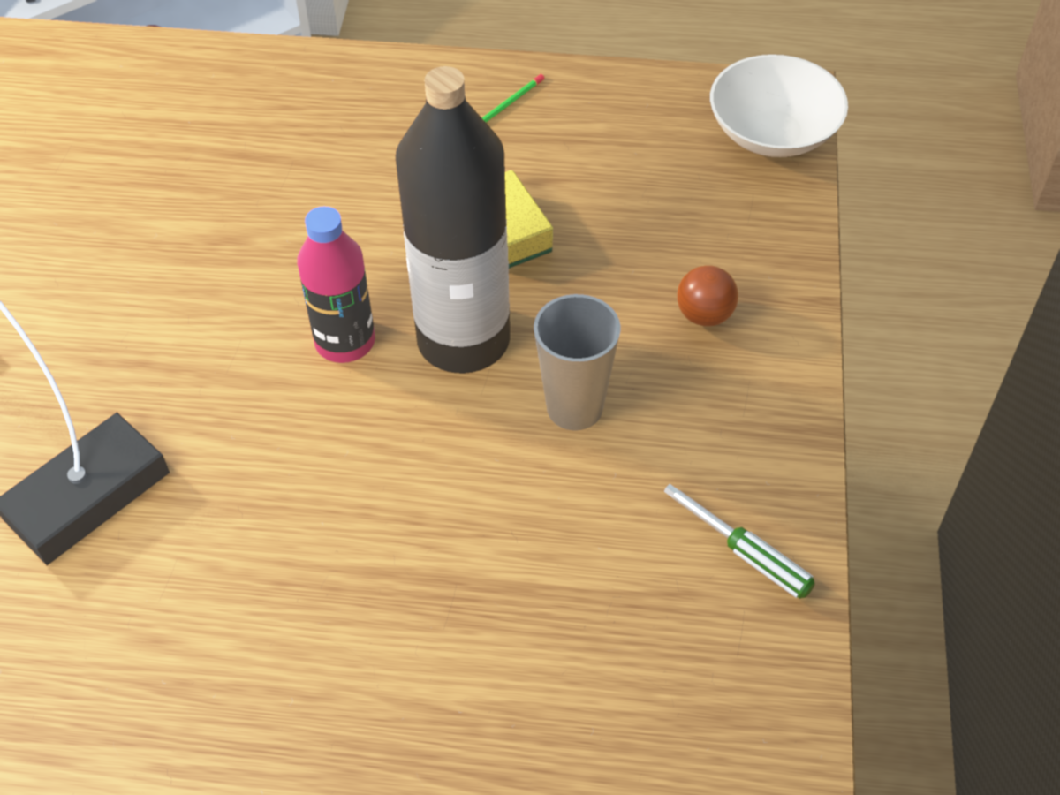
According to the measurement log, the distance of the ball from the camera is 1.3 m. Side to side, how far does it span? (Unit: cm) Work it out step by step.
Depth = 130.0 cm (given)
Opposite edges: (686, 317), (729, 274)
Span in the image = √((729 - 686)² + (317 - 274)²) = 61 px
Focal length ≈ 1420 px
True span = depth · span in the image / focal length = 130.0 · 61 / 1420 = 5.6 cm
